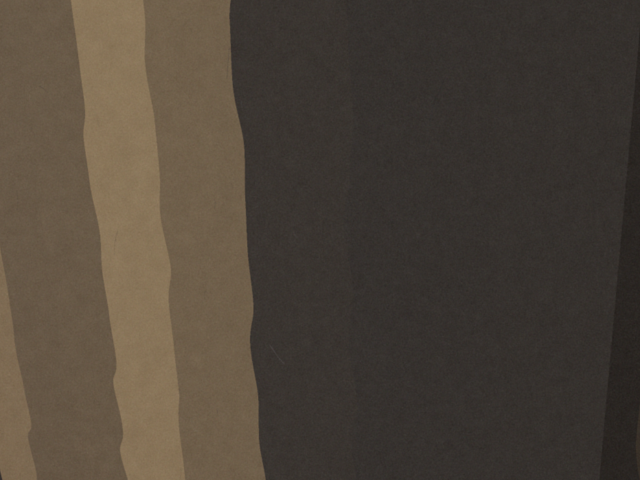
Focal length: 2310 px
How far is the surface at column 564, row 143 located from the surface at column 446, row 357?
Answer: 139 millimeters
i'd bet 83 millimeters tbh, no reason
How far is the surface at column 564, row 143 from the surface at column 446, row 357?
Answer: 139 millimeters
